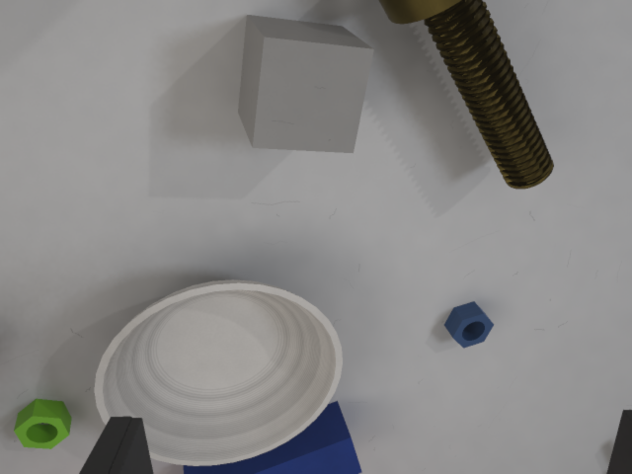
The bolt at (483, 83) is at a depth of 19.3 cm.
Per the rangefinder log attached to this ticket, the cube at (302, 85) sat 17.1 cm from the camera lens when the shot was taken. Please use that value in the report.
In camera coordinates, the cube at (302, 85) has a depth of 17.1 cm.
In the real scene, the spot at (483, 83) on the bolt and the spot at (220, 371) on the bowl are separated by 16.6 cm, point to point.
